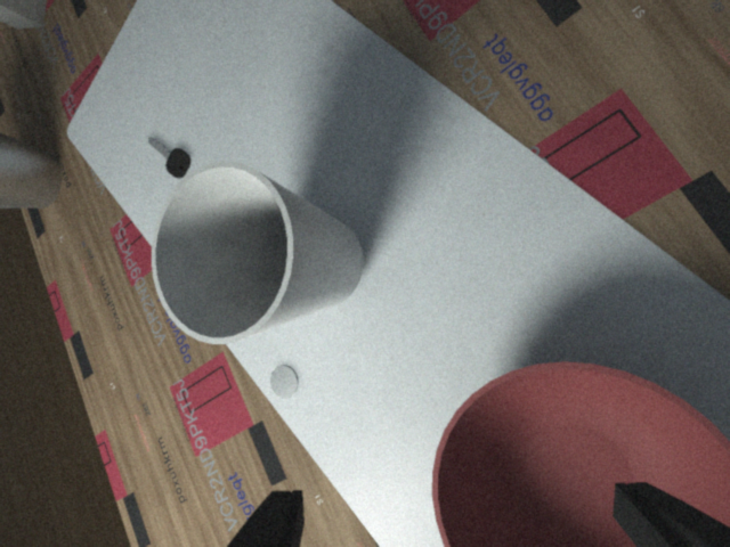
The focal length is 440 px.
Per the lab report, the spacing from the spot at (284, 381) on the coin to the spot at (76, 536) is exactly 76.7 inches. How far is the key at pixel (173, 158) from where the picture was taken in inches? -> 14.3 inches
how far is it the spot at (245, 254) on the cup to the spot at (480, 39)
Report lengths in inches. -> 7.7 inches
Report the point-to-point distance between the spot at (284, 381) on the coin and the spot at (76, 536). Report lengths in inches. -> 76.7 inches
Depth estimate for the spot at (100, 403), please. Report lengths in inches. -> 15.7 inches
